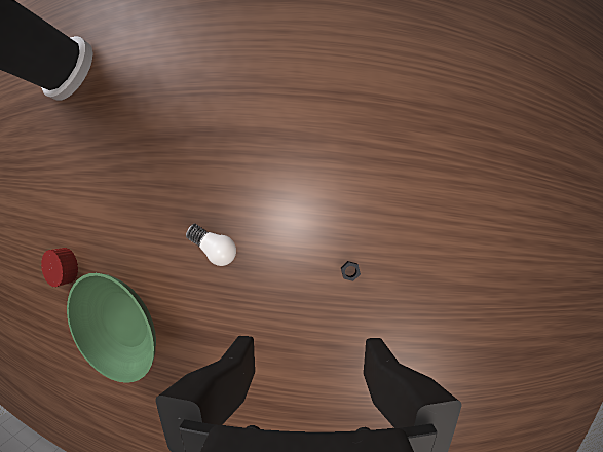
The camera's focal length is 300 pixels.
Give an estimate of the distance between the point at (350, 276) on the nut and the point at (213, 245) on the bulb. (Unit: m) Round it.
Around 0.13 meters
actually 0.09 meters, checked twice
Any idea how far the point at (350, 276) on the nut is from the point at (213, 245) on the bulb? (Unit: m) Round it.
0.09 meters
